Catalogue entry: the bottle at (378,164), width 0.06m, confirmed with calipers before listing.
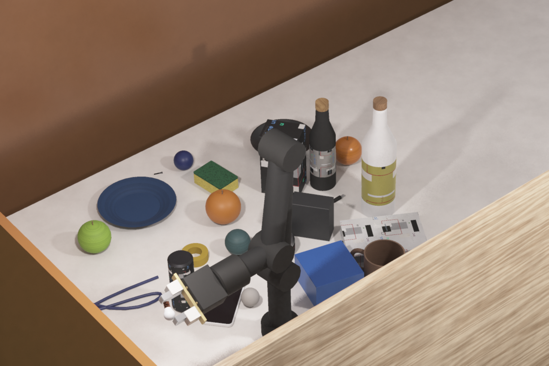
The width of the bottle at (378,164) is 0.06m.
